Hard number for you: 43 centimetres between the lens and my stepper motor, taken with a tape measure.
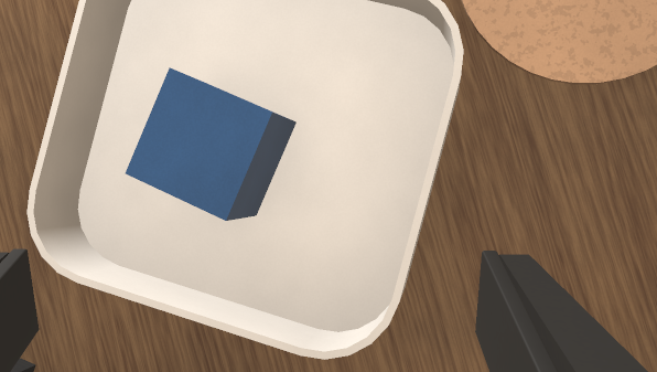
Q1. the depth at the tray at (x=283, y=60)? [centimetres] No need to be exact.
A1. around 29 centimetres

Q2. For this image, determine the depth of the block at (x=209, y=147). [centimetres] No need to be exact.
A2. around 25 centimetres

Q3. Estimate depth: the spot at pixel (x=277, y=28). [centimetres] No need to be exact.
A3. around 29 centimetres

